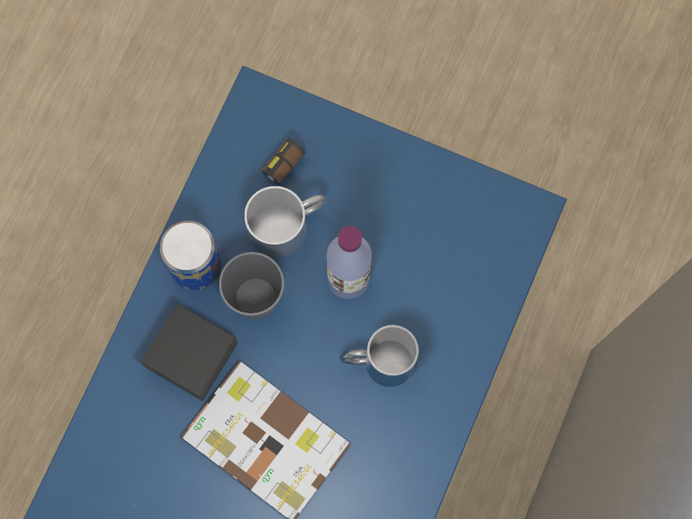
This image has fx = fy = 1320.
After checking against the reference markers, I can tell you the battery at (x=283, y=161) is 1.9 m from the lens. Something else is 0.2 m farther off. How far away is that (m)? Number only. 2.1
